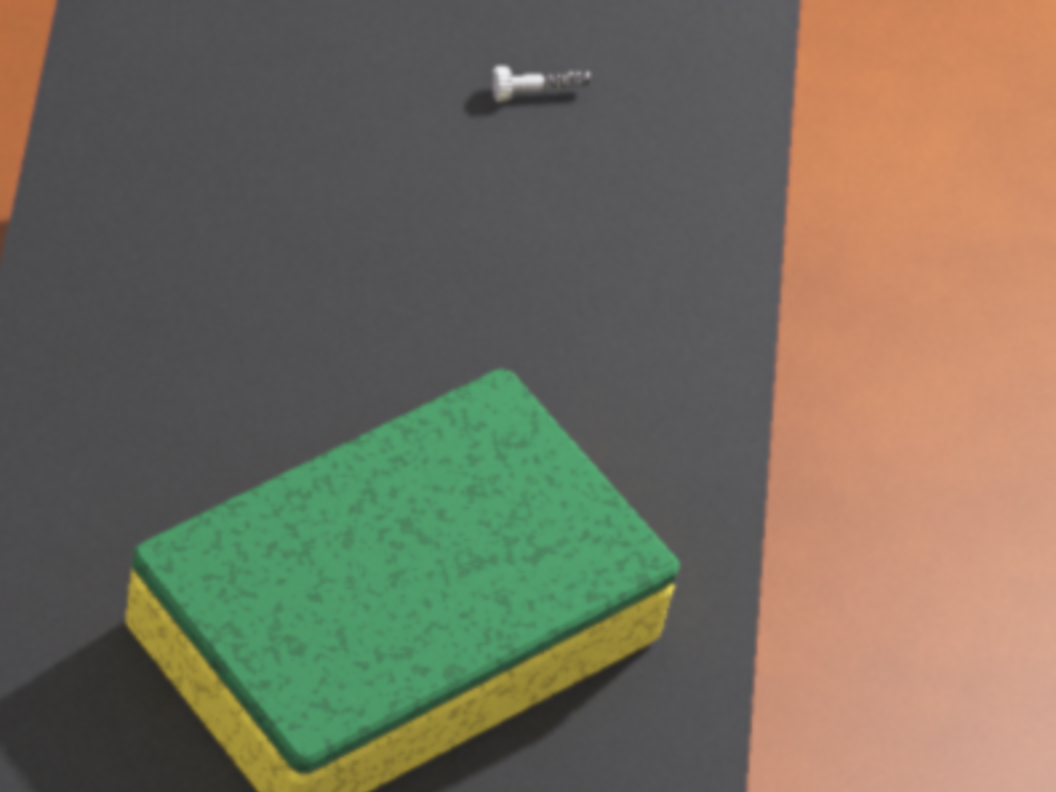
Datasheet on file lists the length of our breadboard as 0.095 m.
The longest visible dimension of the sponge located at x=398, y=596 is 0.096 m.
